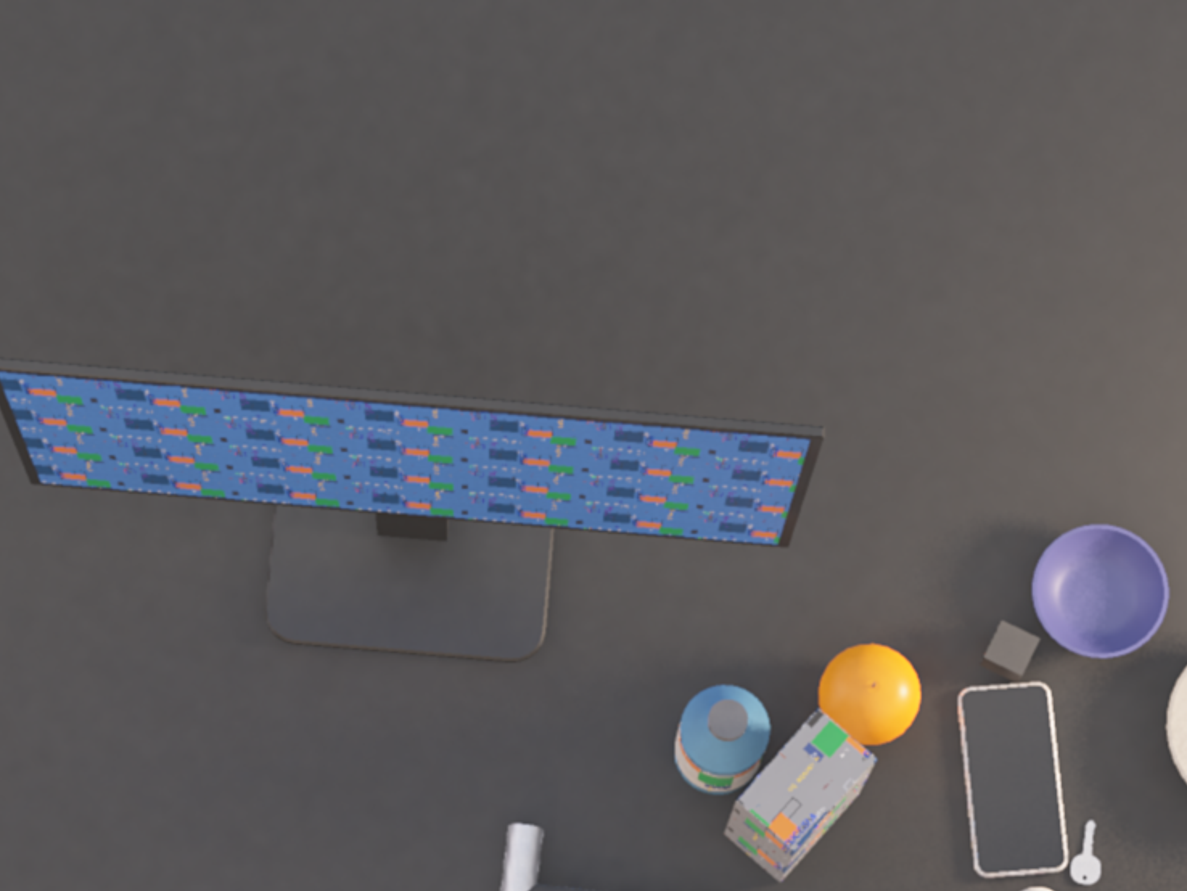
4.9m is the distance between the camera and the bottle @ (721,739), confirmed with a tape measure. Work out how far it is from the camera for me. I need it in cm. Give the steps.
Depth ≈ 490.0 cm (given)
There's nothing to calculate: the depth is 490.0 cm.
